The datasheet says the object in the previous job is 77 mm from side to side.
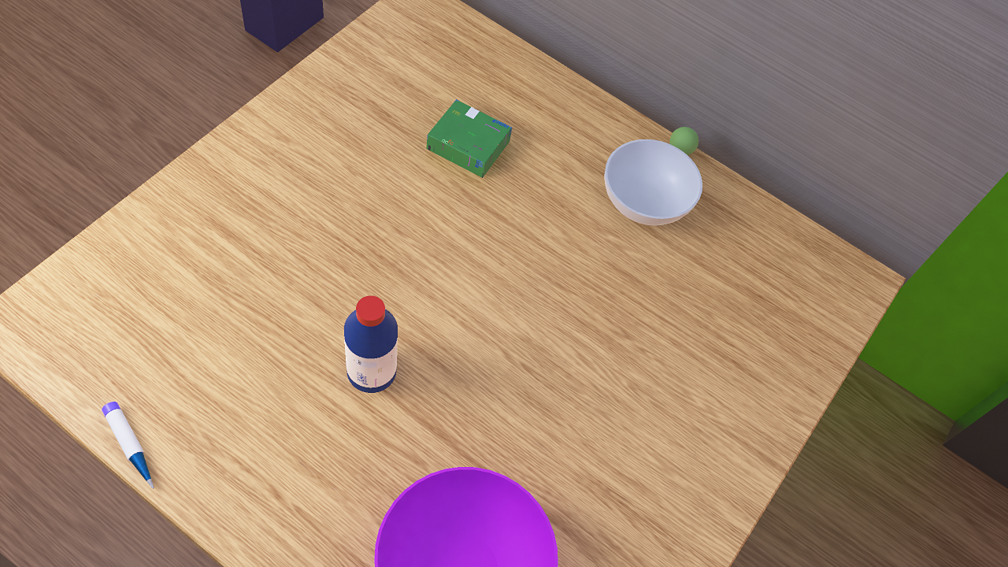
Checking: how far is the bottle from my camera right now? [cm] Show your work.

True size ≈ 5.5 cm
Edge pixels: (345, 344), (397, 344)
Apparent size = 397 - 345 = 52 px
Focal length ≈ 950 px
Depth = focal length * true size / apparent size = 950 * 5.5 / 52 = 100.5 cm
